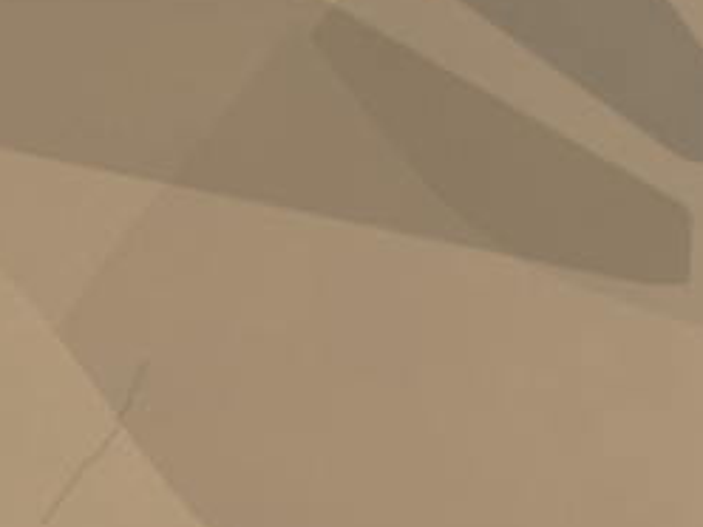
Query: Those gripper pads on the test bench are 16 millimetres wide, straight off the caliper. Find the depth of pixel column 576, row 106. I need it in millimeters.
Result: I'd say 145 millimetres.
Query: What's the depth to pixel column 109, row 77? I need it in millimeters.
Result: Somewhere near 150 millimetres.
